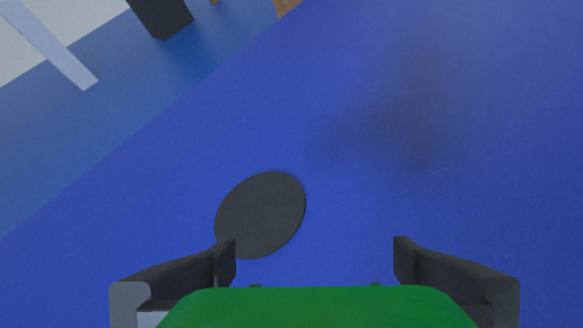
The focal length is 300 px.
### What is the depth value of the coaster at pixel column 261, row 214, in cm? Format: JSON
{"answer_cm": 27.9}

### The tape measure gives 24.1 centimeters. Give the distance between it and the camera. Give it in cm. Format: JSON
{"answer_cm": 24.1}

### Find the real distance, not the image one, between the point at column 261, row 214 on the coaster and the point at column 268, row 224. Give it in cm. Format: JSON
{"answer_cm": 1.2}

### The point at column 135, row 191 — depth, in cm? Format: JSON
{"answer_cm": 32.1}

